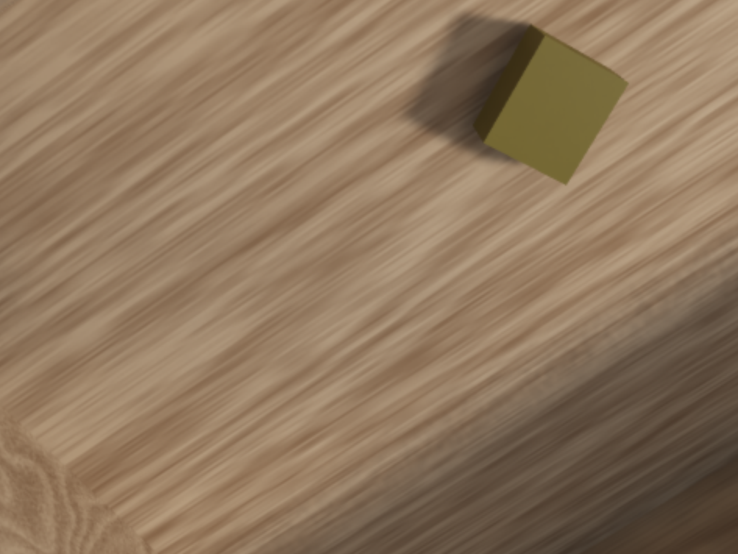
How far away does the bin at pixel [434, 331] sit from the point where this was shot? 22.3 centimeters
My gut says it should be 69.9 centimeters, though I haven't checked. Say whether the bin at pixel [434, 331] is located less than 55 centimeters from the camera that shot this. Yes
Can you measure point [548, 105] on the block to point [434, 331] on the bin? 5.8 centimeters
